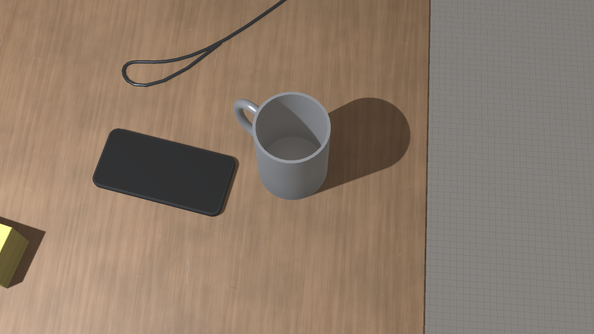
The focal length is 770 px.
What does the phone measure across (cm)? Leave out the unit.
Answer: 6.8
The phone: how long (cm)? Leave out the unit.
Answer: 14.3
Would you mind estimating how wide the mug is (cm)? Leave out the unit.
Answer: 8
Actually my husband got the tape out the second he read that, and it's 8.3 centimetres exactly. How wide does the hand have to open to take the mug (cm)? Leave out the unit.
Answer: 8.3
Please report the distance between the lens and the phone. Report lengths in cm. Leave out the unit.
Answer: 86.1
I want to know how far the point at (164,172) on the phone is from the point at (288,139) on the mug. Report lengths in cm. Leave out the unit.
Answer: 14.4
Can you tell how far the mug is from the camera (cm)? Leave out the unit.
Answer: 87.9
